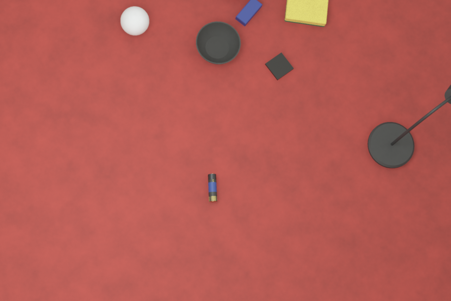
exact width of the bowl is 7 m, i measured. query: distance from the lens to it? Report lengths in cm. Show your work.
7 m can't be right, so I'll go by the picture.
True size ≈ 11.6 cm
Edge pixels: (196, 43), (240, 43)
Size in pixels = 240 − 196 = 44 px
Focal length ≈ 880 px
Distance from the camera = focal length × true size / size in pixels = 880 × 11.6 / 44 = 232.0 cm
